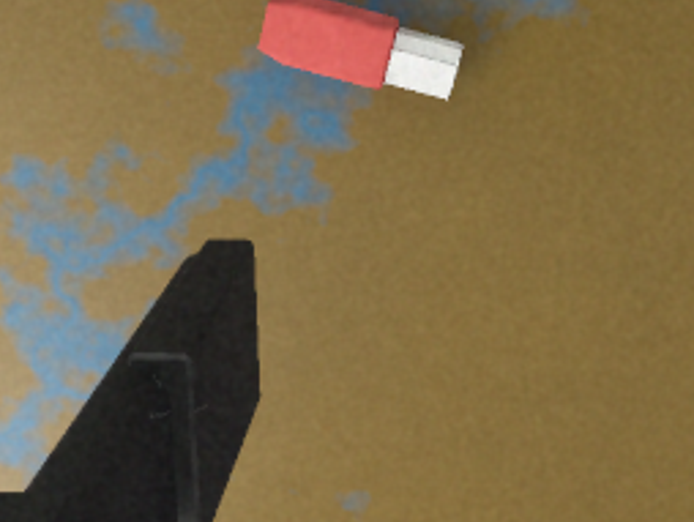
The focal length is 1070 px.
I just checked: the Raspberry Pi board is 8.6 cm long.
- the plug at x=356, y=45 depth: 22.8 cm
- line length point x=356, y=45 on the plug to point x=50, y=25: 7.3 cm
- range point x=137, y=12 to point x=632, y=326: 14 cm
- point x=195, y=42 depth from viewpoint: 24.6 cm
